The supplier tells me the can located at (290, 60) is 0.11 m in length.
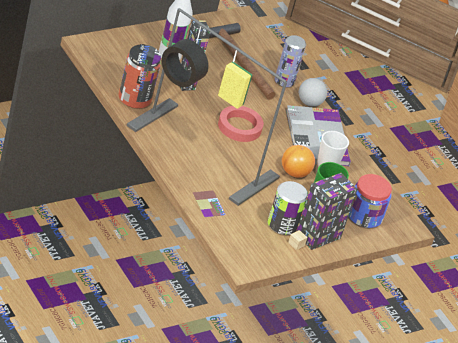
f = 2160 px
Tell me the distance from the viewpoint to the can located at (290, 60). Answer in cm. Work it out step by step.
Real size = 11.0 cm (as stated)
Edges: (284, 79), (297, 36)
Size in the image = √((297 - 284)² + (79 - 36)²) = 45 px
Depth = focal length × real size / size in the image = 2160 × 11.0 / 45 = 528.0 cm
